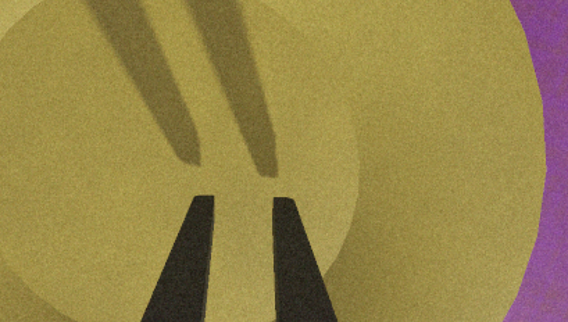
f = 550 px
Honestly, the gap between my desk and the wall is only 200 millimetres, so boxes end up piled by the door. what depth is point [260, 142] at Approximately 131 millimetres.
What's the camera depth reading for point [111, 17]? It's 121 millimetres away.
